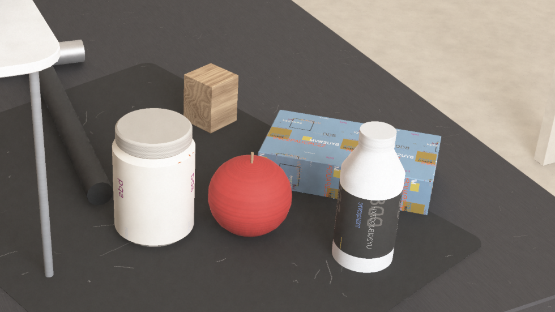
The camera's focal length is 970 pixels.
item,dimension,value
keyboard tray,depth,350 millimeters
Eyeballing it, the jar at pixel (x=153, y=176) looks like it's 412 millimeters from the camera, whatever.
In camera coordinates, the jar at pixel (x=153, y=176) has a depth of 801 millimeters.
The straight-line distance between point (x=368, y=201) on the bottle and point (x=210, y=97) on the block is 269 millimeters.
